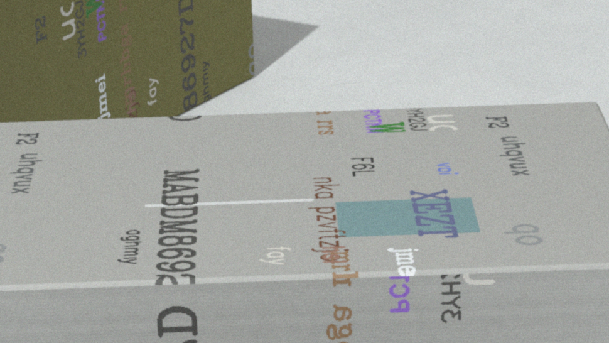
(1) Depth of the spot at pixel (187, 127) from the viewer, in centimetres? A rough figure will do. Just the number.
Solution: 47
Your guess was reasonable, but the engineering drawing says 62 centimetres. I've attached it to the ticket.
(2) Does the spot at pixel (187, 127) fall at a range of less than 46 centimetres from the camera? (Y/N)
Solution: N
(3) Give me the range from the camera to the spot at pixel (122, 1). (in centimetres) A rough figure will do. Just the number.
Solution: 83
